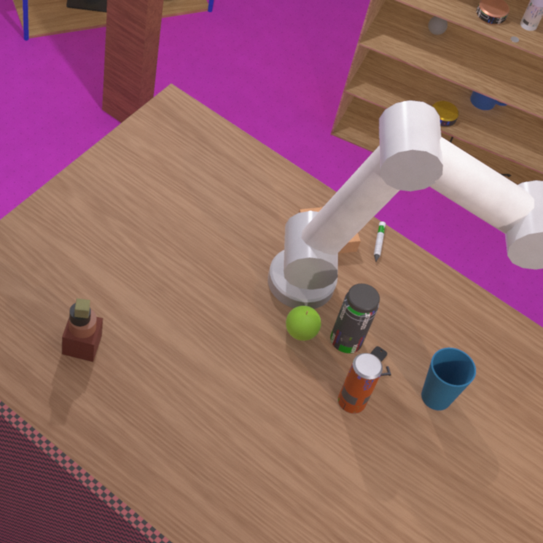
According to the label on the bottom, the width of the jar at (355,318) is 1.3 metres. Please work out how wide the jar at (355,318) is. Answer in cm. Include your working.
1.3 metres can't be right, so I'll go by the picture.
Depth: about 199.1 cm
Edges: (339, 312), (370, 324)
Apparent span = sqrt((370 - 339)^2 + (324 - 312)^2) = 33 px
Focal length: about 1090 px
Real span = depth * apparent span / focal length = 199.1 * 33 / 1090 = 6.0 cm
